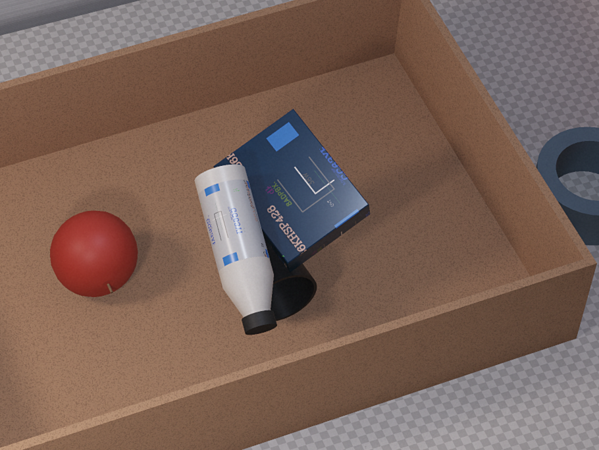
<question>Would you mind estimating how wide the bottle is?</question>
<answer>5 cm</answer>
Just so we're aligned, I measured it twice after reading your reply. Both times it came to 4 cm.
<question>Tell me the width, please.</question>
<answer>4 cm</answer>
